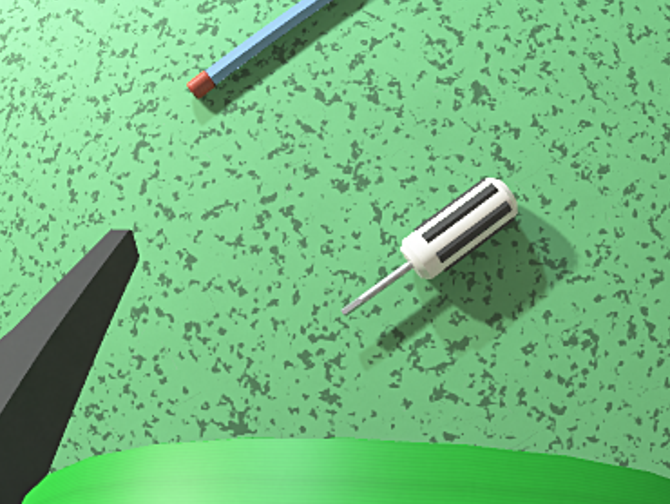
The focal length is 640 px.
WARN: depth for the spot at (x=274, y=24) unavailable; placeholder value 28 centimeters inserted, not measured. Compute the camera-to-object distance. 31.5 centimeters
